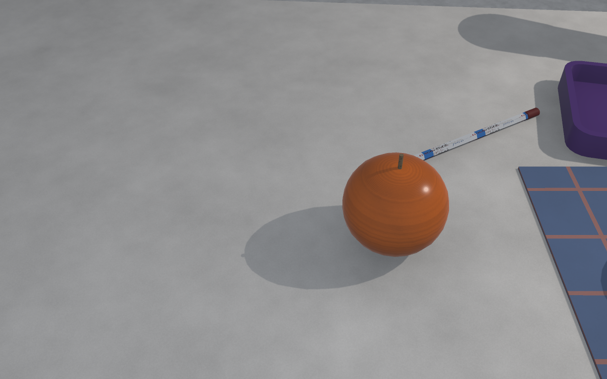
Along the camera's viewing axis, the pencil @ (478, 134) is 447 mm out.
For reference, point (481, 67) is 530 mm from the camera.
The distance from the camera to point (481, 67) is 530 mm.
